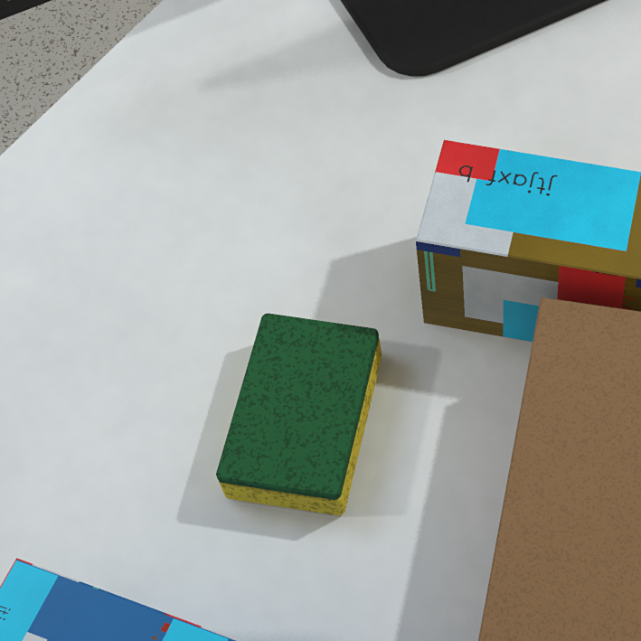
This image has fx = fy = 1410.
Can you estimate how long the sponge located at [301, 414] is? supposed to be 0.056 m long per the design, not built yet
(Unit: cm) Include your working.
Distance ≈ 70.8 cm
Edge pixels: (277, 505), (321, 320)
Size in pixels = √((321 − 277)² + (505 − 320)²) = 190 px
Physical size = distance × size in pixels / focal length = 70.8 × 190 / 1410 = 9.5 cm
